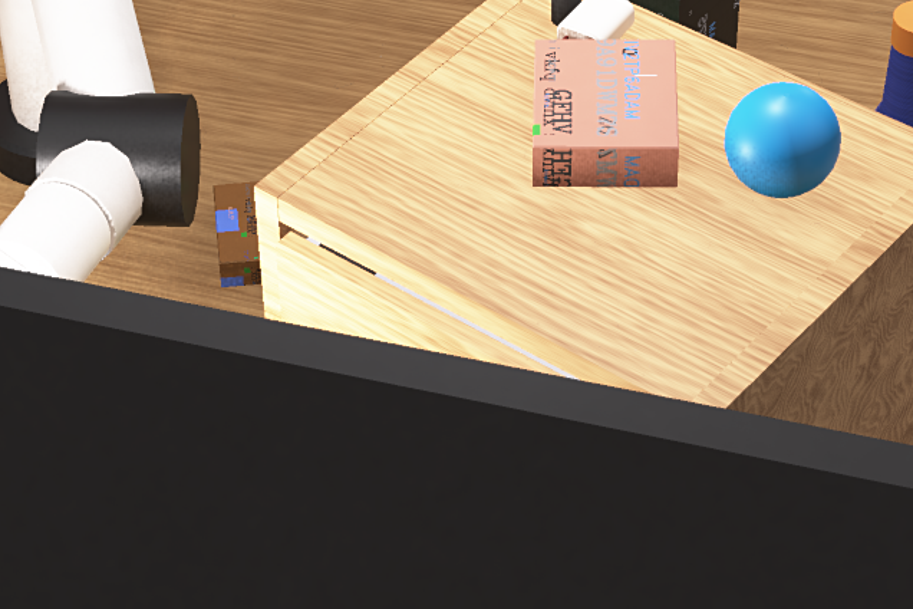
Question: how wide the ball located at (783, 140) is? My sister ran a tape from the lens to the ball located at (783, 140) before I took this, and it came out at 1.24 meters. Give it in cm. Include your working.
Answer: Depth = 124.0 cm (from the question)
Edges: (725, 140), (840, 140)
Apparent size = 840 - 725 = 115 px
Focal length ≈ 2850 px
True size = depth * apparent size / focal length = 124.0 * 115 / 2850 = 5.0 cm
